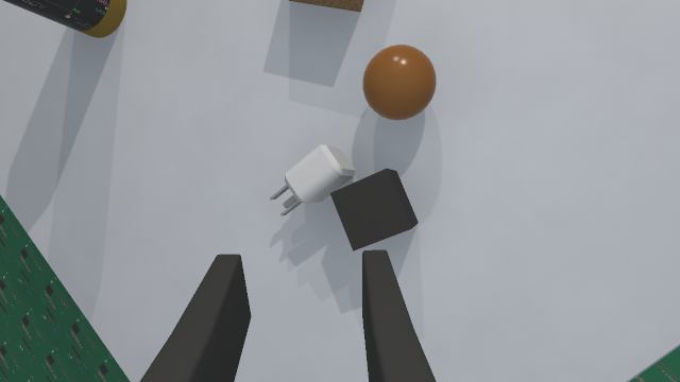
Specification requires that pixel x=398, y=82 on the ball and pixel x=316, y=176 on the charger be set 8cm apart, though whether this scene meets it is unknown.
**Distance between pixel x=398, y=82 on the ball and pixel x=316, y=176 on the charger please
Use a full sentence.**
Between pixel x=398, y=82 on the ball and pixel x=316, y=176 on the charger, the distance is 7cm.

